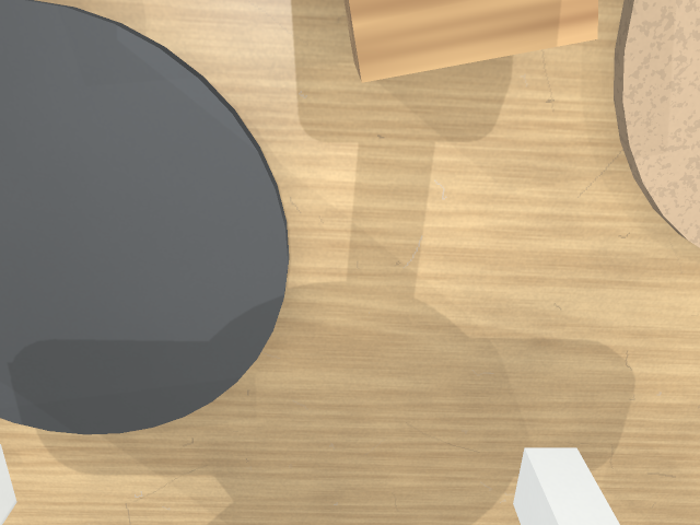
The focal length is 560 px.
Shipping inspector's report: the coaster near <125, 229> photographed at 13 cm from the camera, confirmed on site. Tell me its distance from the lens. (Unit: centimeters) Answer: 13
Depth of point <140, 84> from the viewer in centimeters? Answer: 12
